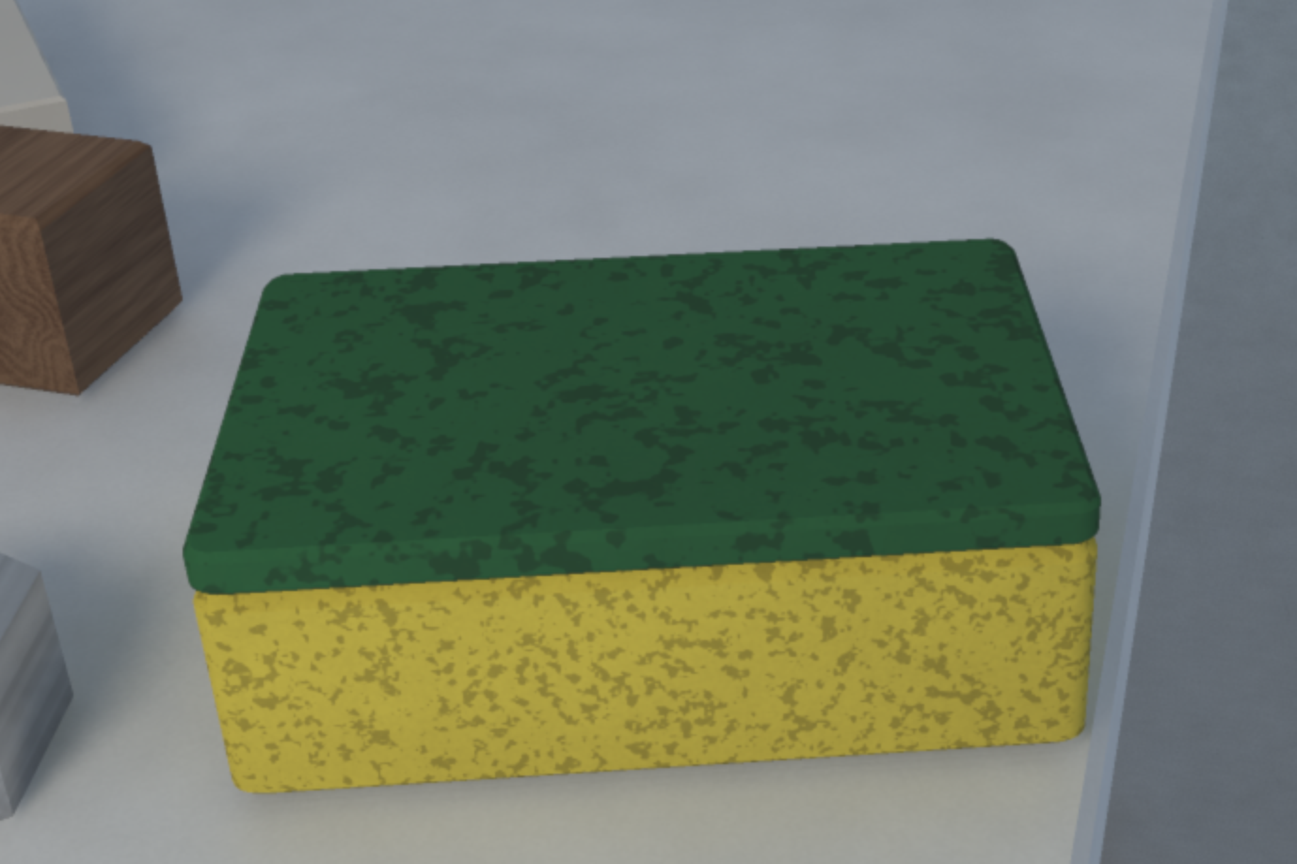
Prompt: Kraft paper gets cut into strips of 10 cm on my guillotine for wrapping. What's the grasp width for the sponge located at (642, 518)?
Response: 10.3 cm

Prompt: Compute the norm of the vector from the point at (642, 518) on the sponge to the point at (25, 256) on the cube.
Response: 13.5 cm

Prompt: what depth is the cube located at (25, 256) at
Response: 31.5 cm

